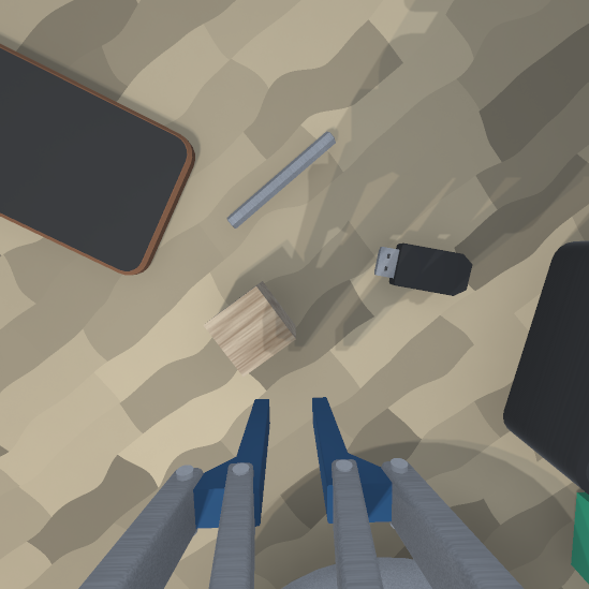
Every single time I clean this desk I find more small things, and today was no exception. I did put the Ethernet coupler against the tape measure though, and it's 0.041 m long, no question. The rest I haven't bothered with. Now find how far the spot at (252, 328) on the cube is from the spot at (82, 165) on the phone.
0.111 m
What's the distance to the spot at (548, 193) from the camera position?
0.168 m
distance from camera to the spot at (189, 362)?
0.177 m
